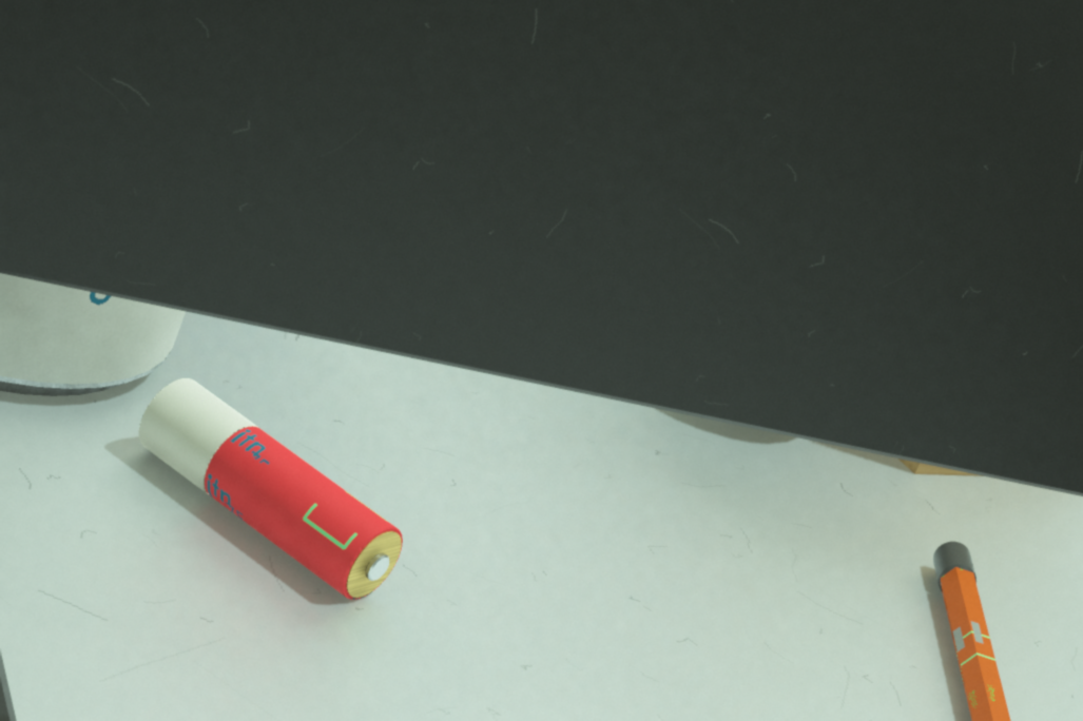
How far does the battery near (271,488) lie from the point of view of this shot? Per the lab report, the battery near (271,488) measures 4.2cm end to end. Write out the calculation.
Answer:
Physical size = 4.2 cm, as given
Endpoints: (151, 402), (388, 574)
Apparent size = √((388 - 151)² + (574 - 402)²) = 293 px
Focal length ≈ 3270 px
Depth = focal length × physical size / apparent size = 3270 × 4.2 / 293 = 46.9 cm
